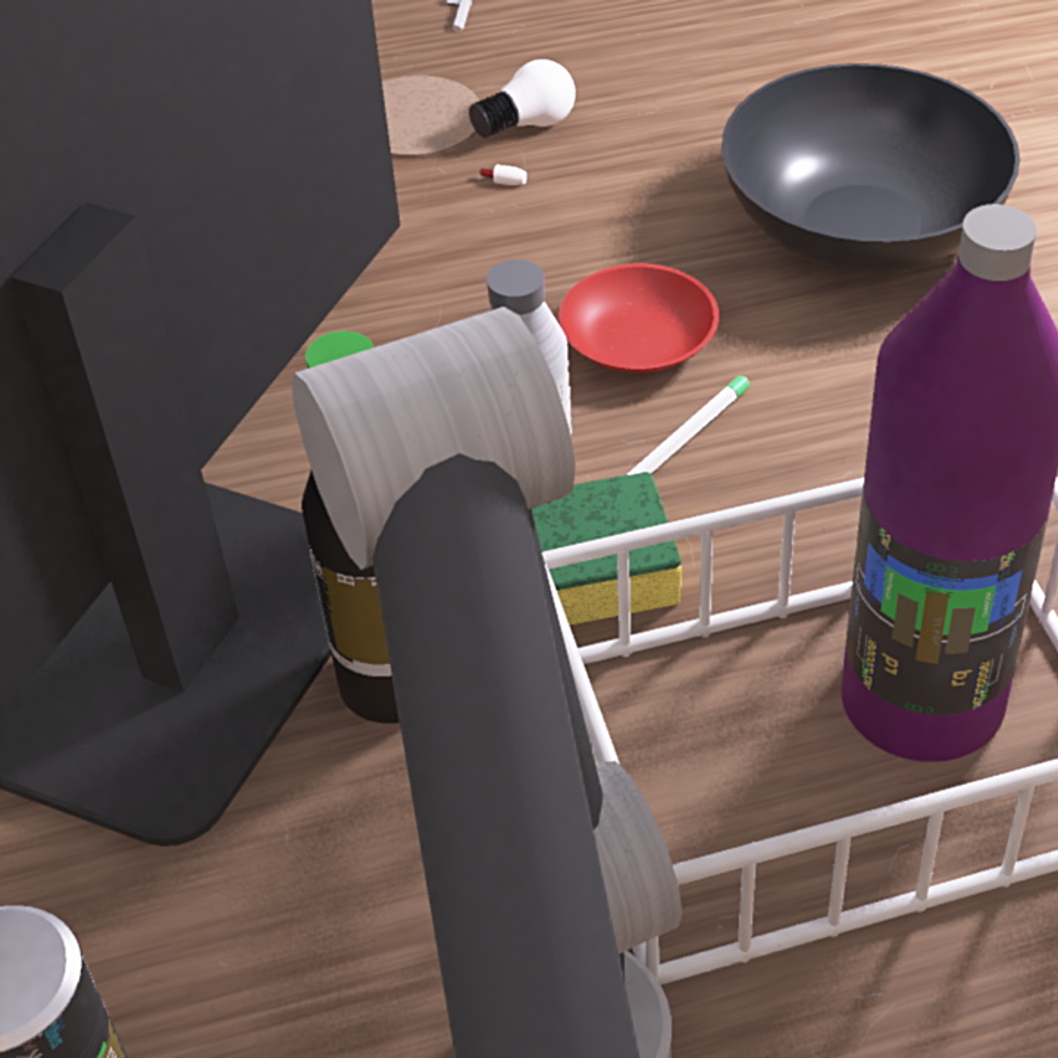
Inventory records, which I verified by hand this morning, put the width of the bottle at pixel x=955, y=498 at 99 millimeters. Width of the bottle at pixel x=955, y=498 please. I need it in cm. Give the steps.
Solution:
Physical span = 9.9 cm (from the question)
No estimate is needed, so the answer is 9.9 cm.
